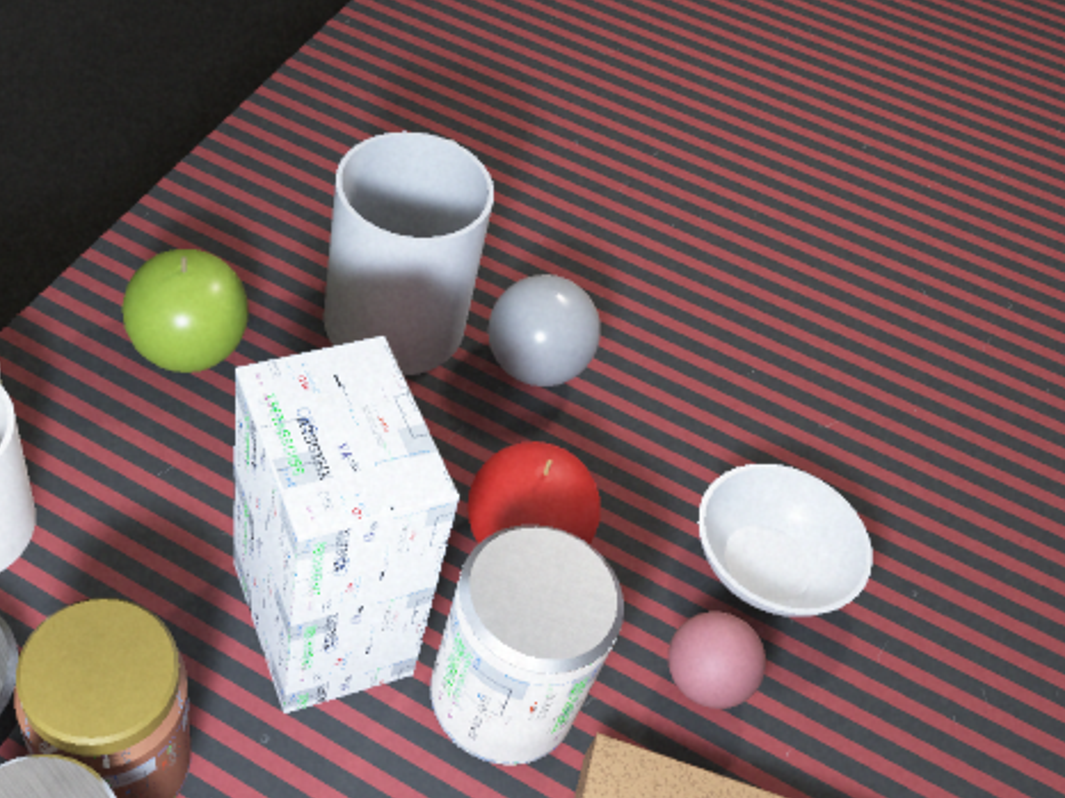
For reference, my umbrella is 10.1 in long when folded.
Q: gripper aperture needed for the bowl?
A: The bowl: about 3.7 in.
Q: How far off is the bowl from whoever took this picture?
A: Somewhere near 28.2 in.
